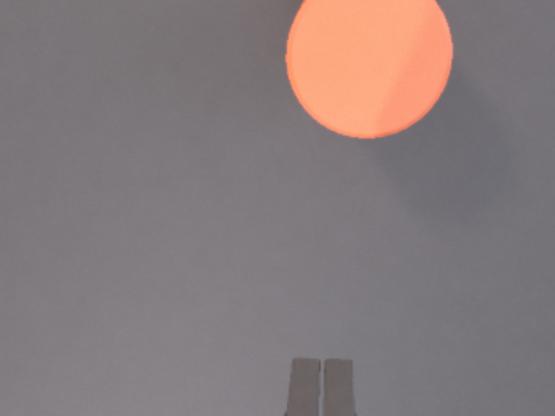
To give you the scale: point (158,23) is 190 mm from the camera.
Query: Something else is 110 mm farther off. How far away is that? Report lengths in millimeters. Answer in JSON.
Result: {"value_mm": 300}
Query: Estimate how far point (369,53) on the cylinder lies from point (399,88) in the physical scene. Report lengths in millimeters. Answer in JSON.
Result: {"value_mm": 12}
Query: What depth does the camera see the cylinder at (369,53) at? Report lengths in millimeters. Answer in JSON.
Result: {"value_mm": 132}
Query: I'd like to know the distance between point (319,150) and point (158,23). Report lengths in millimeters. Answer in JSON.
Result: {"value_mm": 75}
